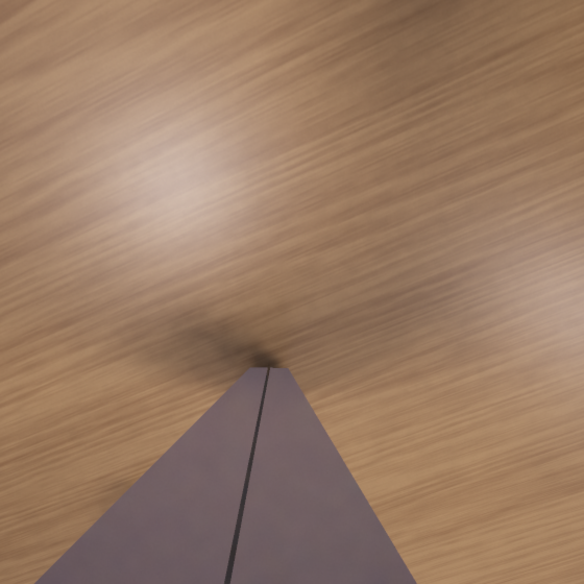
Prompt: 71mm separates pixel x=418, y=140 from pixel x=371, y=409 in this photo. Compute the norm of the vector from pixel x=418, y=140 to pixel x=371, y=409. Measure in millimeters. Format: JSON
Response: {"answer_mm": 71}

